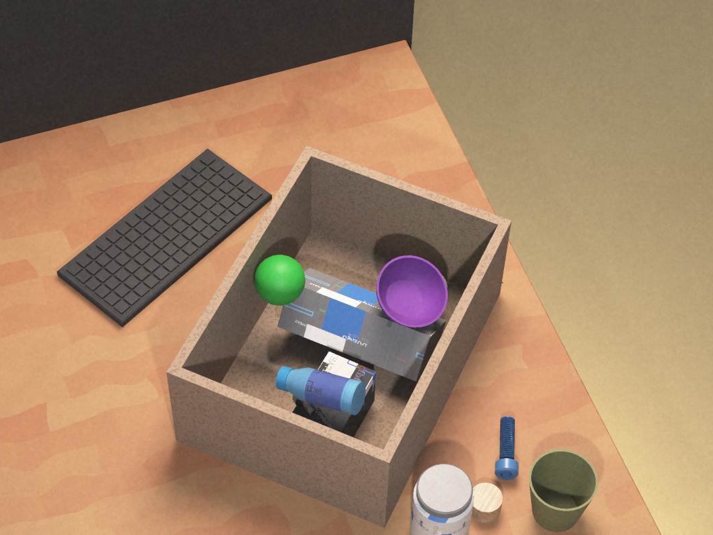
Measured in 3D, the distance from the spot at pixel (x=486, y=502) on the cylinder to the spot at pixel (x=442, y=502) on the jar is 12 cm.
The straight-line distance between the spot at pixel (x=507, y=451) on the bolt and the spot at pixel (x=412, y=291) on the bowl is 25 cm.
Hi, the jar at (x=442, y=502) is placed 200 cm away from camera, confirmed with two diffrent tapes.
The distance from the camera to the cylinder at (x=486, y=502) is 210 cm.
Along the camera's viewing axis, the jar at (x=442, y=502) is 200 cm out.
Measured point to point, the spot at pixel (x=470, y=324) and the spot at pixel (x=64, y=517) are 58 cm apart.
